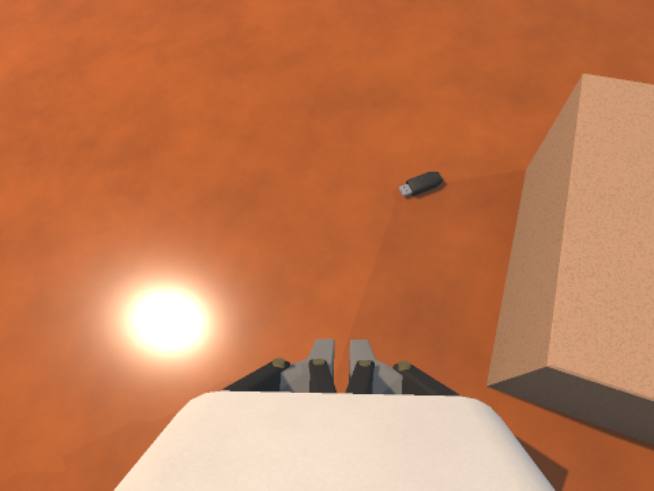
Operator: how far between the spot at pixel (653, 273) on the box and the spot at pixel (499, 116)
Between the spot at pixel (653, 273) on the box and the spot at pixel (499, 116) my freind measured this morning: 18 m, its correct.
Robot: Roughly 18.5 centimeters. The 18 m figure must have the wrong number or unit.
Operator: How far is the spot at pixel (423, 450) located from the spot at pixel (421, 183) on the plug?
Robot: 20.6 centimeters.
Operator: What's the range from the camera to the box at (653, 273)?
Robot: 13.6 centimeters.
